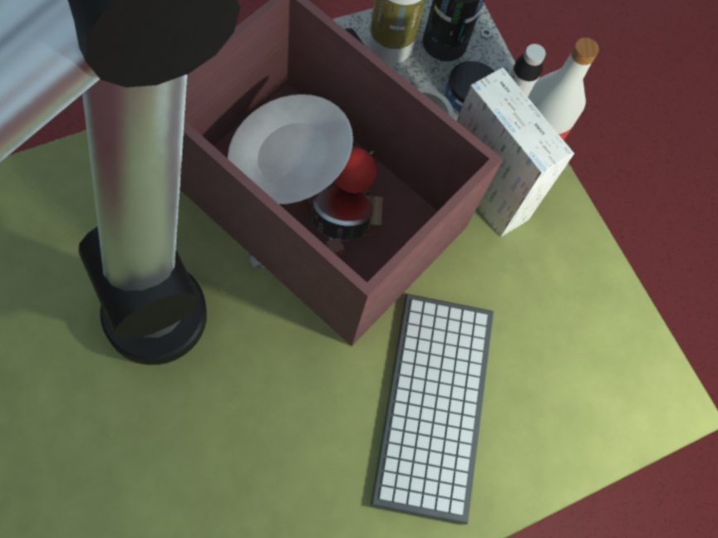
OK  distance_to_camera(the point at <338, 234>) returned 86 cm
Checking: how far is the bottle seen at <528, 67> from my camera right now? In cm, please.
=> 95.5
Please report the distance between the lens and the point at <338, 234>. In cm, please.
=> 86
